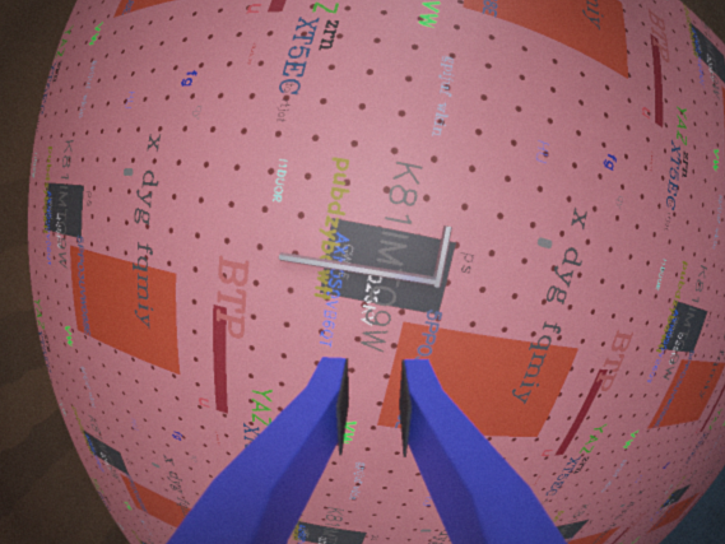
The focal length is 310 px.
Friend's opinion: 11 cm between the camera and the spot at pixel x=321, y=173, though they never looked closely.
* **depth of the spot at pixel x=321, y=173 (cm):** 15
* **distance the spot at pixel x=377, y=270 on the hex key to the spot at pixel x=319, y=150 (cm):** 7
